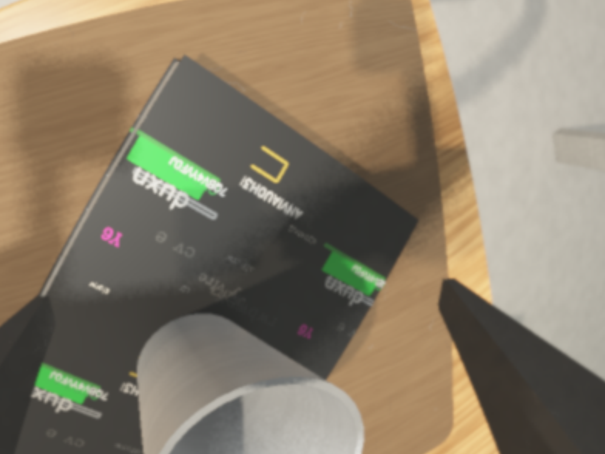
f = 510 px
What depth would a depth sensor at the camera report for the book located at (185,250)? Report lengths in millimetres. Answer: 227mm
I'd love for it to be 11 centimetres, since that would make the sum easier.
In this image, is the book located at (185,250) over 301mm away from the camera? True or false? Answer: false
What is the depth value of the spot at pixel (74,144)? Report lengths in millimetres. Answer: 211mm
